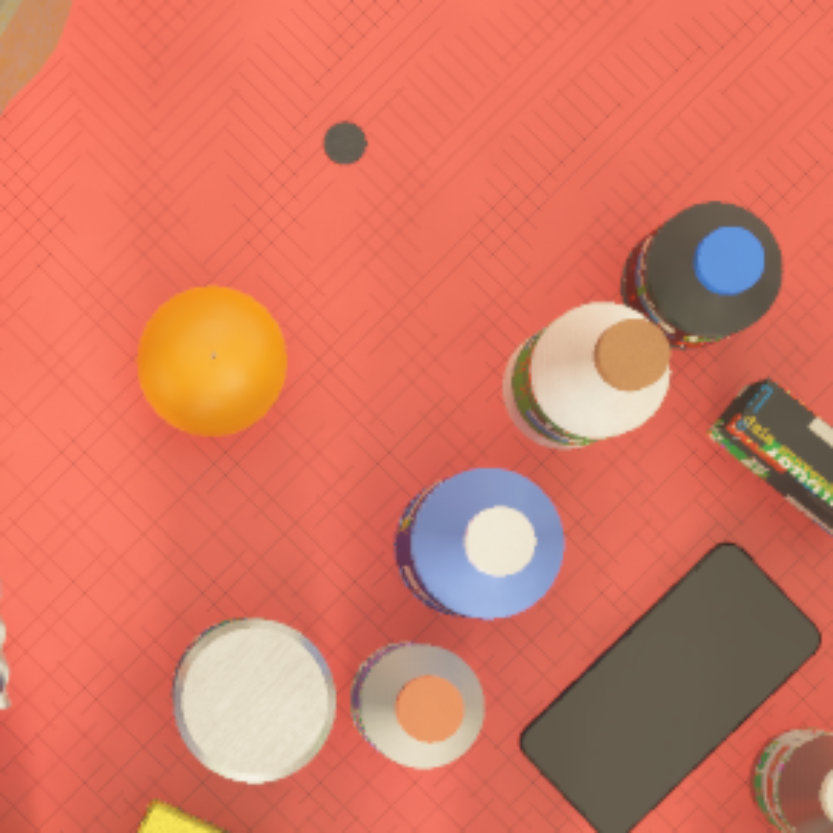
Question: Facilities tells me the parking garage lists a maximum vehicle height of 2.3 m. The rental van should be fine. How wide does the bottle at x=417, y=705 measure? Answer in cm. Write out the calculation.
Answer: Depth ≈ 148.8 cm
Edge pixels: (351, 705), (484, 705)
Size in pixels = 484 - 351 = 133 px
Focal length ≈ 3250 px
True size = depth · size in pixels / focal length = 148.8 · 133 / 3250 = 6.1 cm
